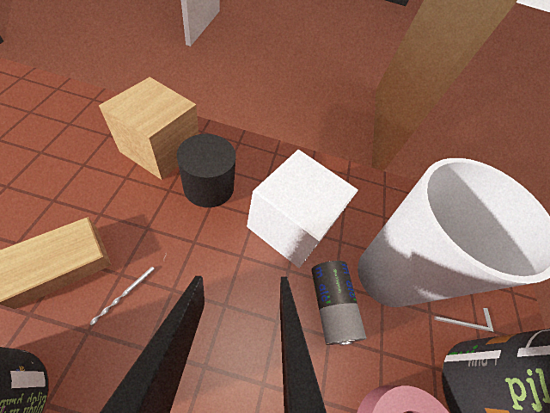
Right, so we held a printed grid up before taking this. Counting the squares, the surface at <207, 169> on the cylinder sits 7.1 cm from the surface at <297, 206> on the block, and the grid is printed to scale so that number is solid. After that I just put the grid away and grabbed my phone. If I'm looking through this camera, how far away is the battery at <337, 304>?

Around 17.7 cm.

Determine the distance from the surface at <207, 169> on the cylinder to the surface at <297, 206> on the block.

7.1 cm.

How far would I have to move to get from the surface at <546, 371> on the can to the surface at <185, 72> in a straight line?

Around 190.8 cm.

